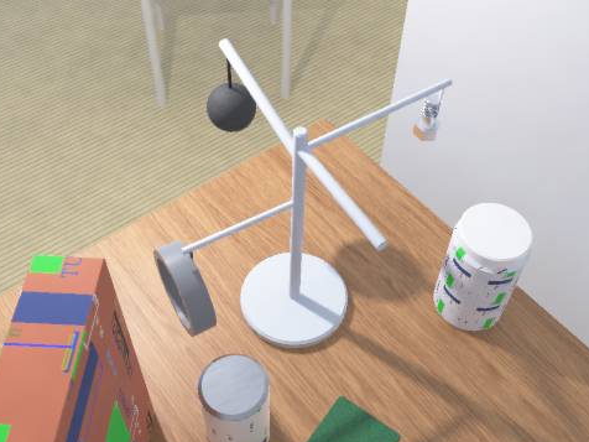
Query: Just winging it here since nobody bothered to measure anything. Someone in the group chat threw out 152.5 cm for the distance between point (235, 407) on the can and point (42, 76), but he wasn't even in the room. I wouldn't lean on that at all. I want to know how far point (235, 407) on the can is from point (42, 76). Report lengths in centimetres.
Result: 184.6
